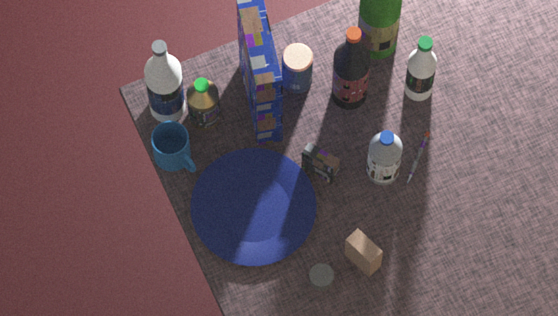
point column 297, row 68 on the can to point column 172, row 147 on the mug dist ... 1 foot
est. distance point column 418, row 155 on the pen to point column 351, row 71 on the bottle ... 0.9 feet
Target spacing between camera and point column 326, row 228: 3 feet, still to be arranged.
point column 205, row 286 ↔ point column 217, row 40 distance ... 2.2 feet
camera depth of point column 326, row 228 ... 13 feet
